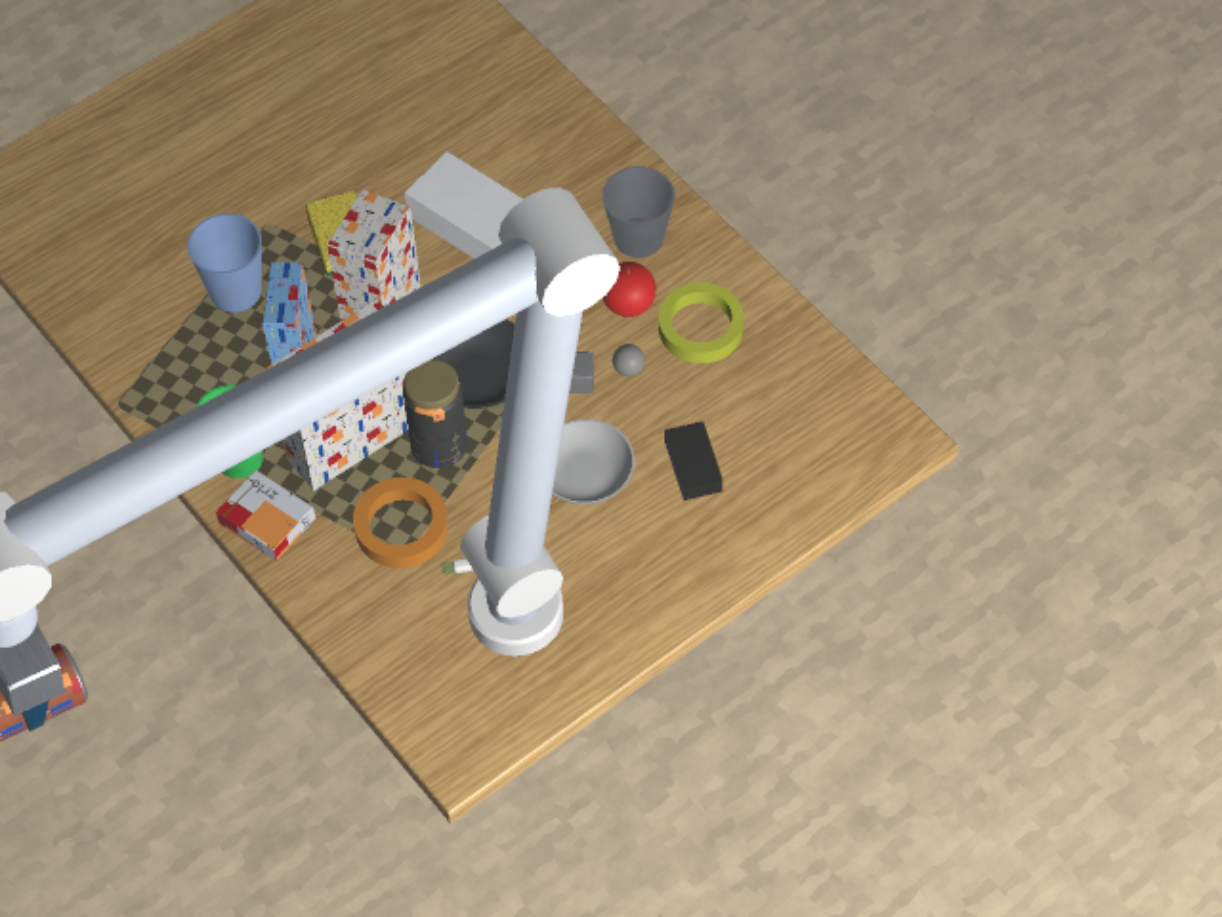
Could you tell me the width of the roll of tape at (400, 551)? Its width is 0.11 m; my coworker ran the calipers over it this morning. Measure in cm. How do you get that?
Real size: about 11.0 cm (given)
No estimate is needed, so the answer is 11.0 cm.
